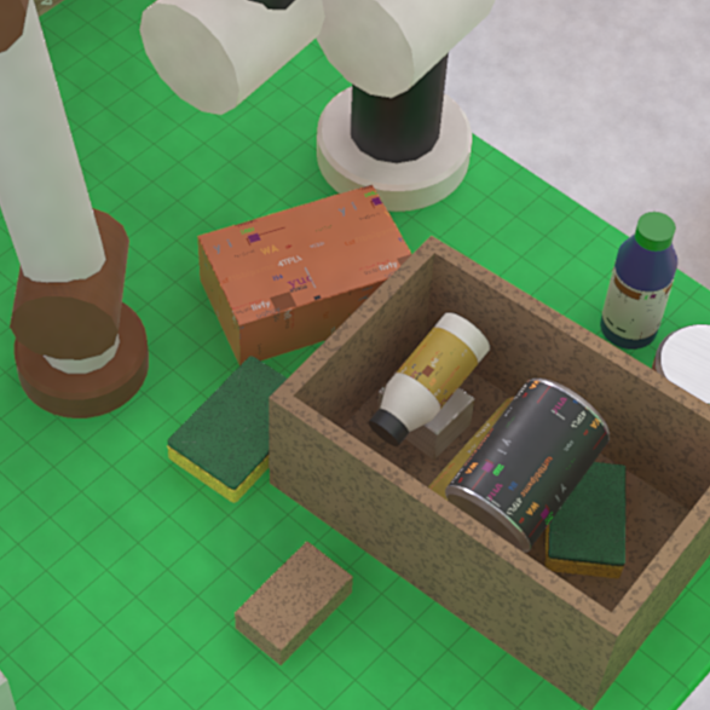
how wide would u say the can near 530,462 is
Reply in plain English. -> I'd say 72 mm.
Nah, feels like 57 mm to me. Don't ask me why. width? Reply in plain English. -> Around 72 mm across.
